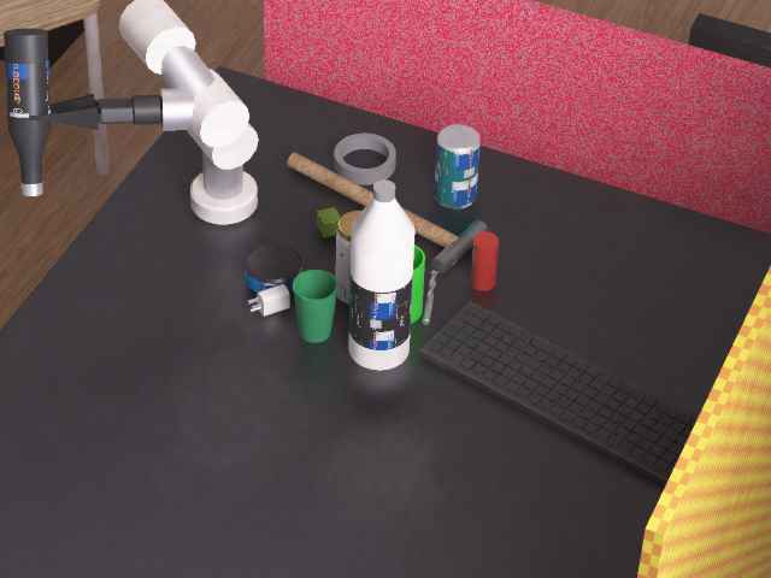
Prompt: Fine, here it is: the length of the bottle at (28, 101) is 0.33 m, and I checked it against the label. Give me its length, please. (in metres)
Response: 0.33 m

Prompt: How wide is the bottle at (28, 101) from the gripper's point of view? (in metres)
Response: About 0.08 m

